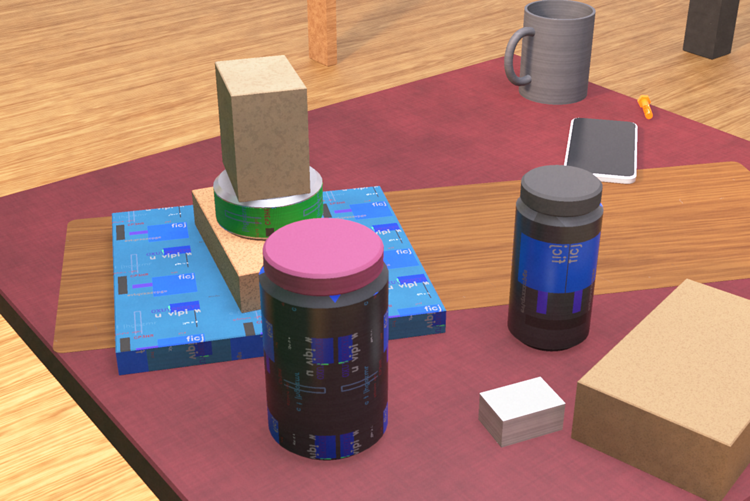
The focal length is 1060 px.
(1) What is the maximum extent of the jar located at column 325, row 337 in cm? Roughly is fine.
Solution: 15
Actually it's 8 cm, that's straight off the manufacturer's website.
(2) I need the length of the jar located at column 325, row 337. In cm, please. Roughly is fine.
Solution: 8
